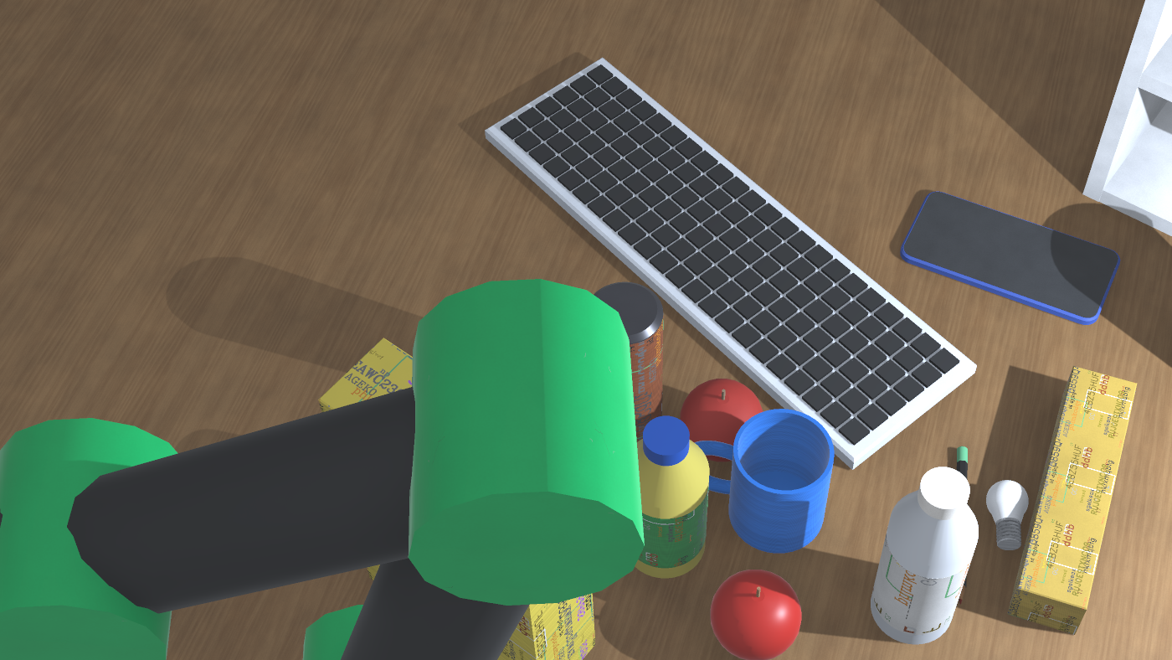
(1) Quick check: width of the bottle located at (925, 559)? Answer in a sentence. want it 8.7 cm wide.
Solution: The true width of the bottle located at (925, 559) is 5.4 cm.
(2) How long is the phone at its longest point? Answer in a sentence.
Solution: The overall length of the phone works out to 15.9 cm.
